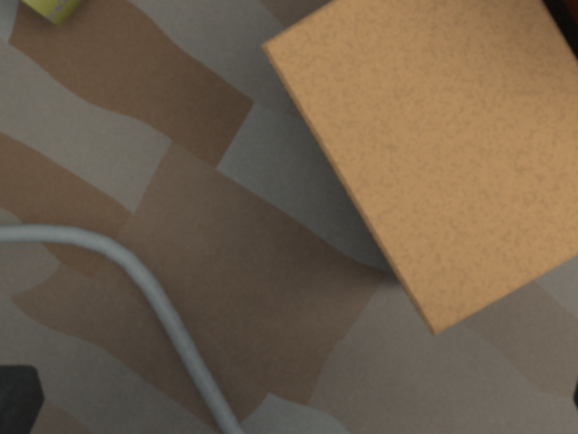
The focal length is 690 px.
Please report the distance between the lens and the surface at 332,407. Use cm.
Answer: 19.4 centimetres.
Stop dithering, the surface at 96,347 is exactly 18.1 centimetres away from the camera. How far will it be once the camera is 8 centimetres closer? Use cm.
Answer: 10.1 centimetres.
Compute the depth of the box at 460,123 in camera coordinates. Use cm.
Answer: 11.4 centimetres.
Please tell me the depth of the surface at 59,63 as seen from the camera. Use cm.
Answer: 17.9 centimetres.
